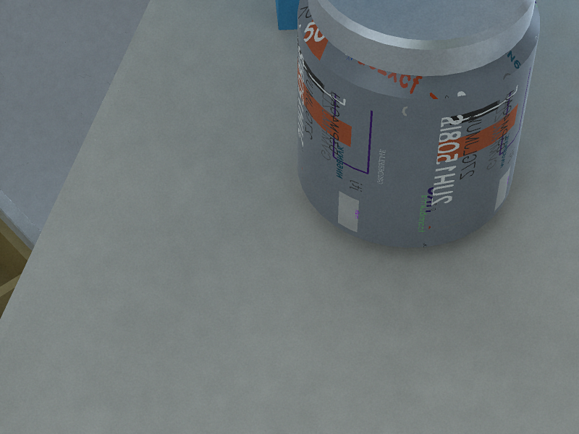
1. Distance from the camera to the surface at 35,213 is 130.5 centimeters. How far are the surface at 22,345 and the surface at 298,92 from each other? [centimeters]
12.7 centimetres.
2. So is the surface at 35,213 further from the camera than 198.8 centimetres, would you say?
Nope.
